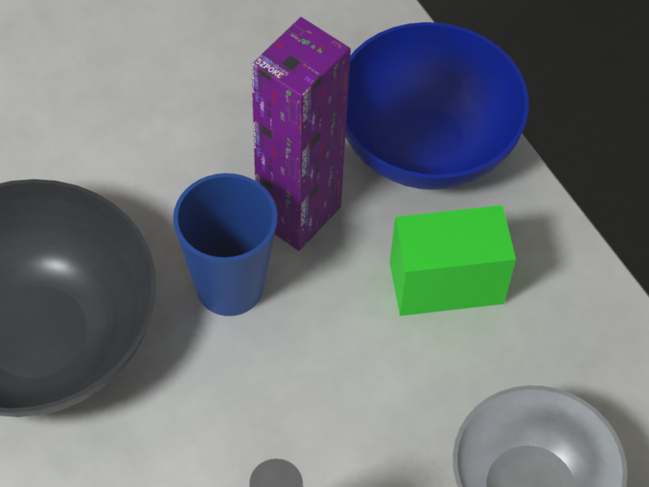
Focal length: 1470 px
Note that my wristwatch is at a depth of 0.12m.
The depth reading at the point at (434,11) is 2.247m.
